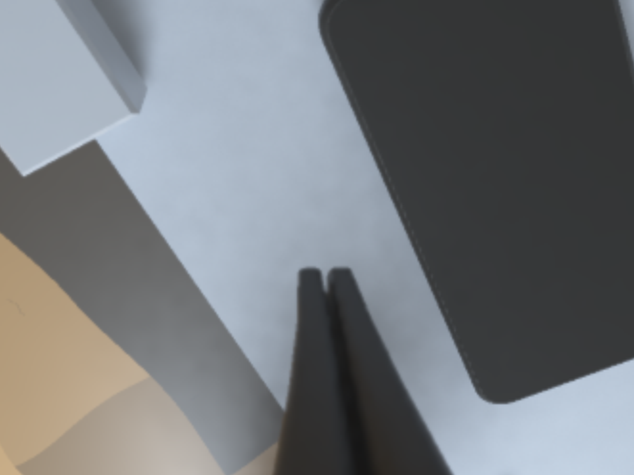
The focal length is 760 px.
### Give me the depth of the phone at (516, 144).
20 cm

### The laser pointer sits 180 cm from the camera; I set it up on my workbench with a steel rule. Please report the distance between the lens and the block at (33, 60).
17 cm

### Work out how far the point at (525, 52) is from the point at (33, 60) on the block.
12 cm

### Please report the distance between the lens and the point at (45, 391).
24 cm

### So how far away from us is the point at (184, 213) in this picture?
21 cm

